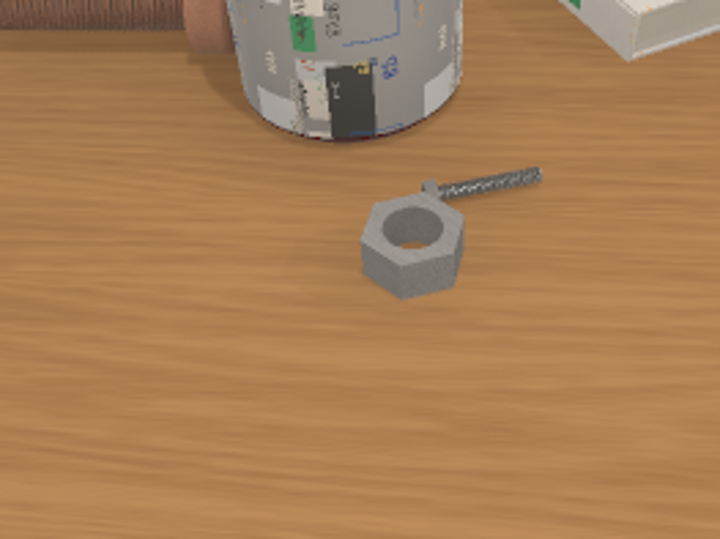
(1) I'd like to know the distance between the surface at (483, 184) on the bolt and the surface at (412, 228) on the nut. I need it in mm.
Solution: 27 mm
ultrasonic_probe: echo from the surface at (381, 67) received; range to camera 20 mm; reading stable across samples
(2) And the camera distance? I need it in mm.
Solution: It looks closer to 281 mm, so I'd double-check that 20 mm.
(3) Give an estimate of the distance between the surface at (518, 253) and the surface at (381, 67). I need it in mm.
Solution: 69 mm
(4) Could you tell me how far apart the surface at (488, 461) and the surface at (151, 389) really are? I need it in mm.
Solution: 88 mm
